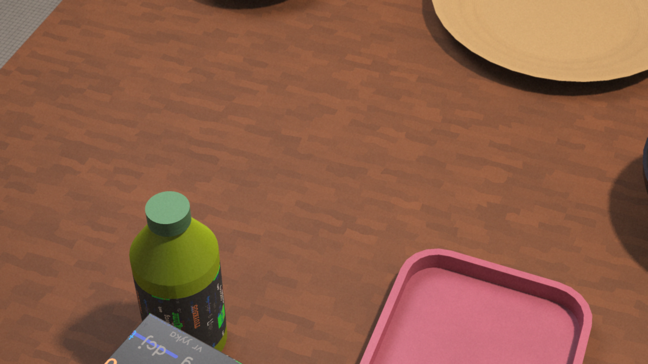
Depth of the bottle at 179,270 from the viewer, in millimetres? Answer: 699 millimetres
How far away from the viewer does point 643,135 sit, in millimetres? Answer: 959 millimetres
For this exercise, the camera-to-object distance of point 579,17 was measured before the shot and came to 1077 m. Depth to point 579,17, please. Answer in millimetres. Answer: Roughly 1077 millimetres. The 1077 m figure must have the wrong number or unit.
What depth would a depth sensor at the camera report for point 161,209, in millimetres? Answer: 688 millimetres
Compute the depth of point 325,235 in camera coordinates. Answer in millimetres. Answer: 870 millimetres
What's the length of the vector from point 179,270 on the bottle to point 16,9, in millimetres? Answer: 1764 millimetres
